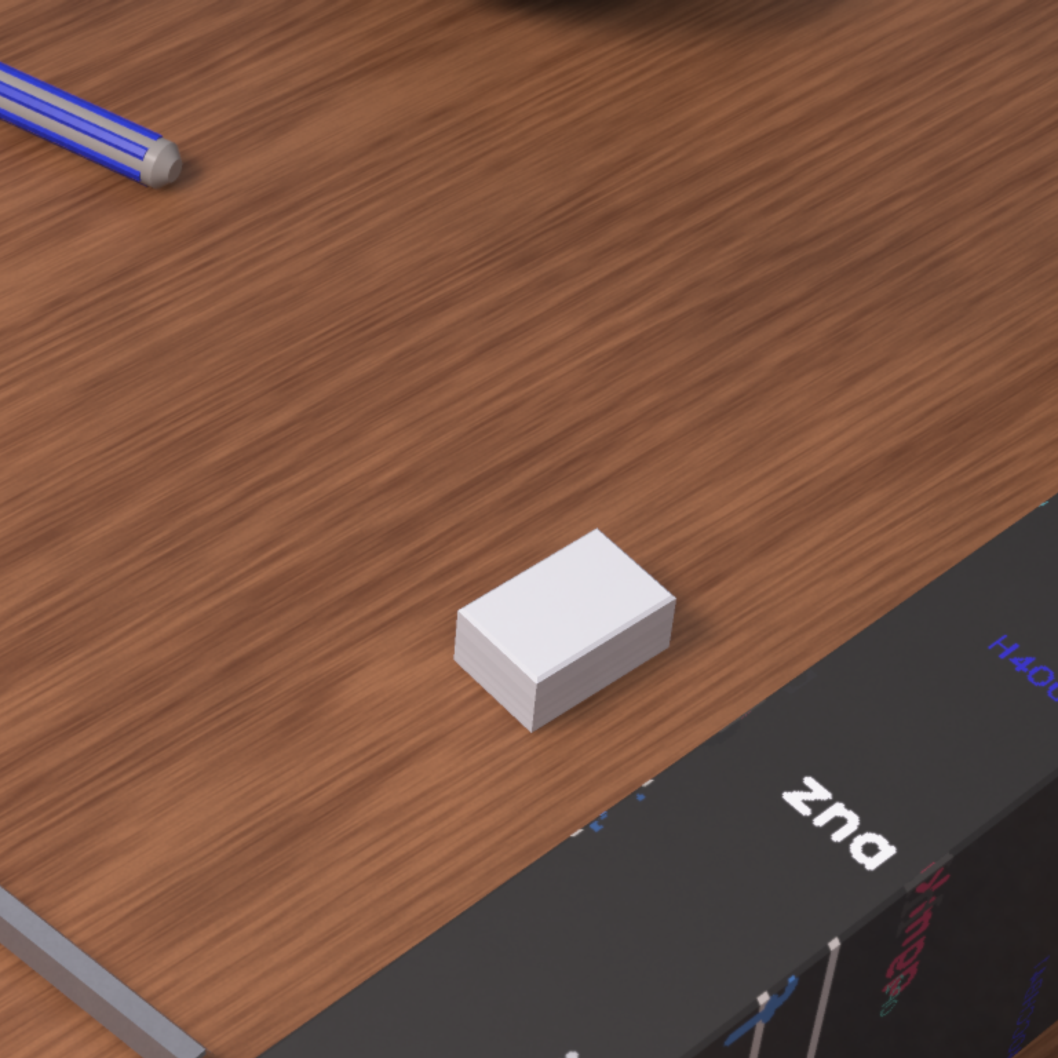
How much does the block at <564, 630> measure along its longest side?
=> 36 mm.
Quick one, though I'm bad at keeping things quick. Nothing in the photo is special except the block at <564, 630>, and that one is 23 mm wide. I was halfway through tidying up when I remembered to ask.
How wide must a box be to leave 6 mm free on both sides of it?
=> 35 mm.
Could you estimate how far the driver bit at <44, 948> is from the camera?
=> 513 mm.
